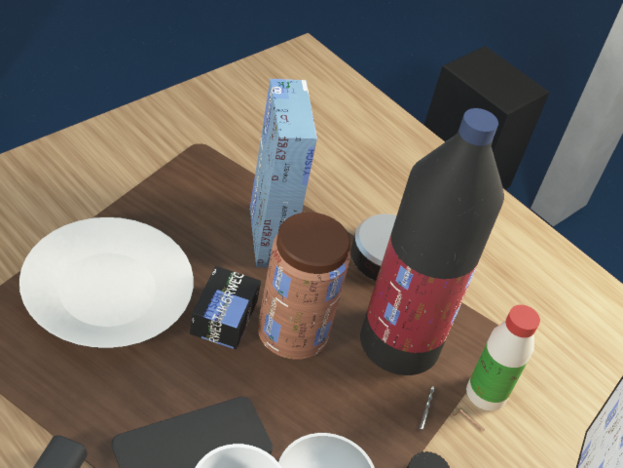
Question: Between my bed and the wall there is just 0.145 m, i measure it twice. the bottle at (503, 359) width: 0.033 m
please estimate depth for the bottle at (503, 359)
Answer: 0.744 m

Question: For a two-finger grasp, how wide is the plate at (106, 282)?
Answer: 0.139 m

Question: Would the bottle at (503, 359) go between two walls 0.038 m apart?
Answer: yes

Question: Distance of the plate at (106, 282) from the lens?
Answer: 0.817 m

